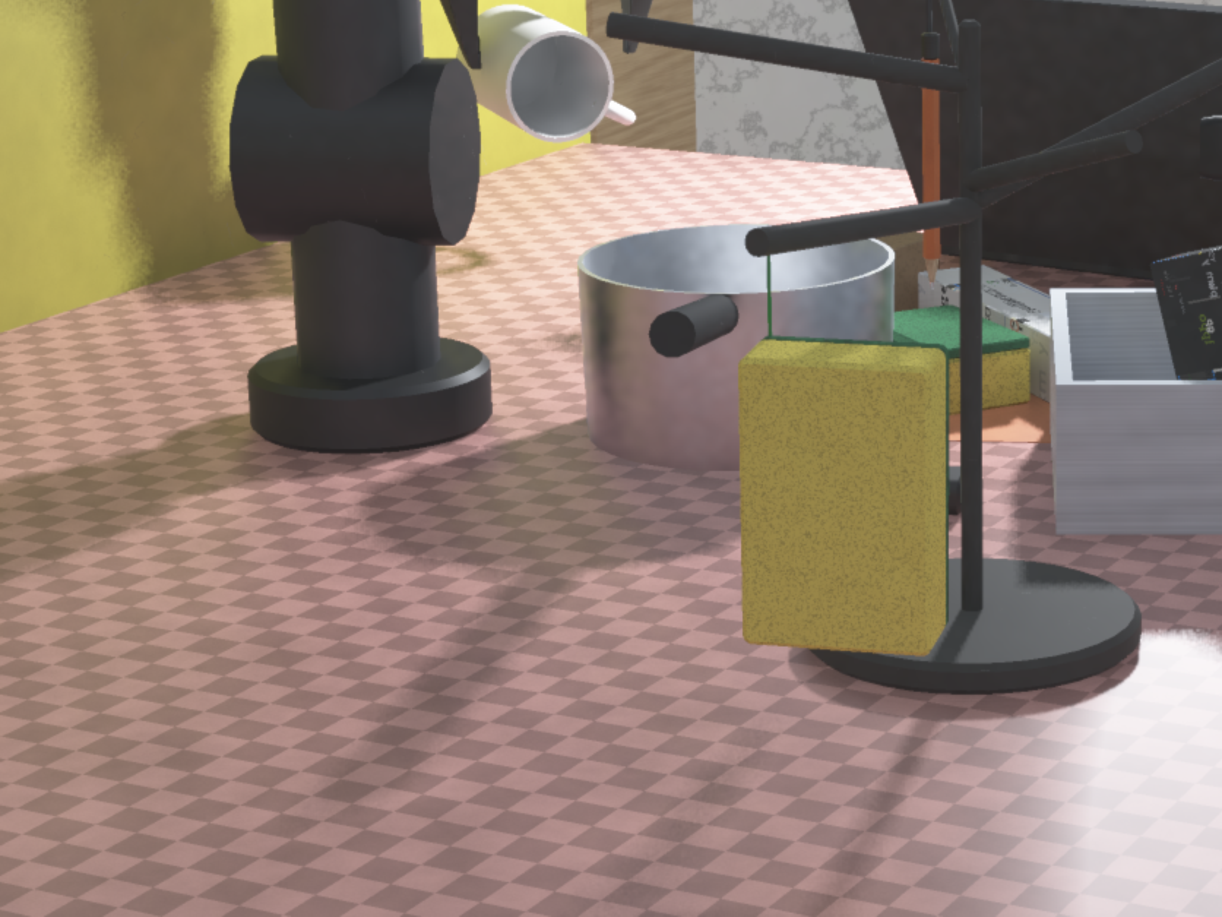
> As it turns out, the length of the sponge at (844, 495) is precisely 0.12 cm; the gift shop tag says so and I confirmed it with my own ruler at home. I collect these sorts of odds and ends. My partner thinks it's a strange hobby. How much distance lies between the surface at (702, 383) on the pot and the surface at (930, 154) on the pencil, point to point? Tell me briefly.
Approximately 0.21 m.
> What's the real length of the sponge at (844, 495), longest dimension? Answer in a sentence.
That 0.12 cm doesn't fit this picture. I'd estimate 0.12 m.
